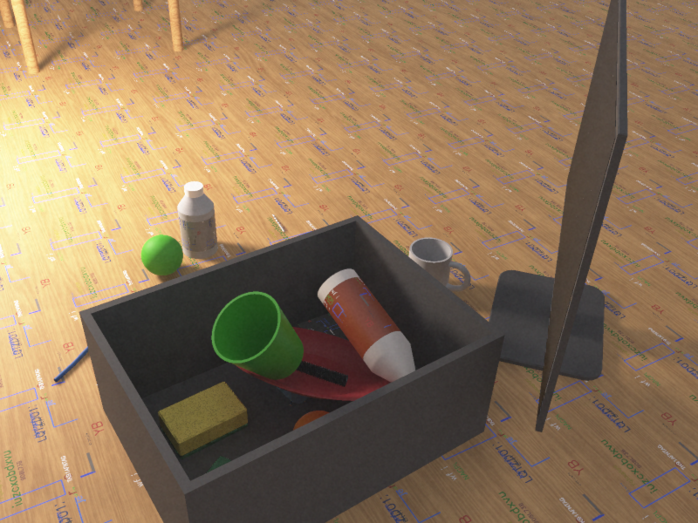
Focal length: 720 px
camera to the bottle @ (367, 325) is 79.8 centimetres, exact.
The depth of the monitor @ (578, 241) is 70.2 centimetres.
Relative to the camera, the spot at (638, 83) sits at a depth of 172.3 centimetres.
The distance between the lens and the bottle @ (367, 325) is 79.8 centimetres.
